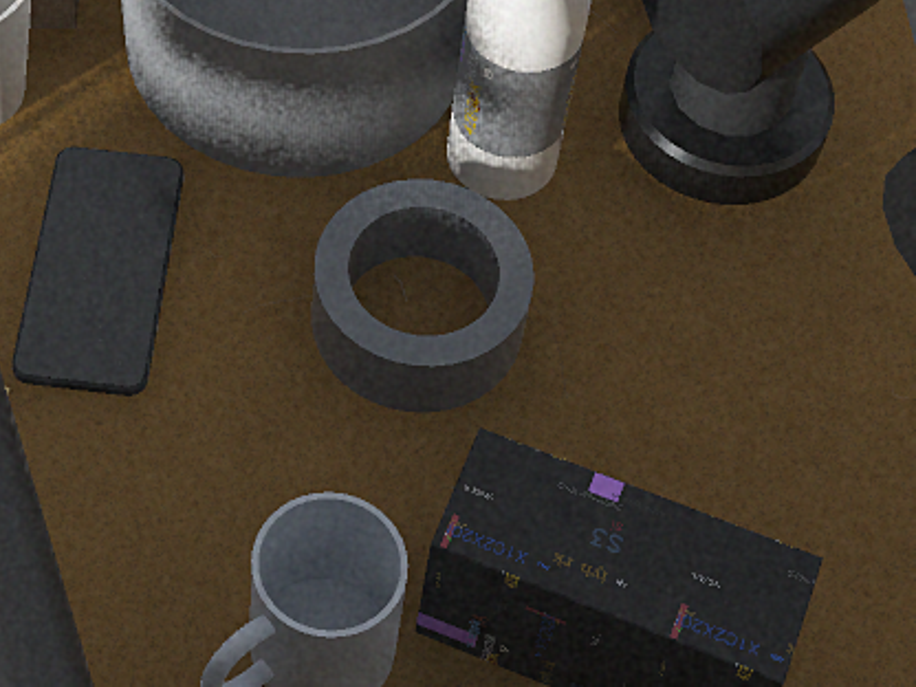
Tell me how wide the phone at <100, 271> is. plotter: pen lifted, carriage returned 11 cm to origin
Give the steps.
Depth: about 117.8 cm
Edges: (34, 259), (164, 282)
Apparent span = sqrt((164 - 34)^2 + (282 - 259)^2) = 132 px
Focal length: about 2260 px
Actual span = depth * apparent span / focal length = 117.8 * 132 / 2260 = 6.9 cm
